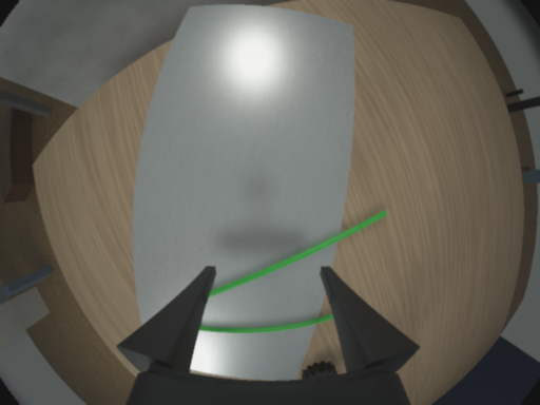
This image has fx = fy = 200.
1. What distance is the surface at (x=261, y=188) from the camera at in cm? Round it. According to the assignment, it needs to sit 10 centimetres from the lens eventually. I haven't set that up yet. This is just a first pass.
18 centimetres
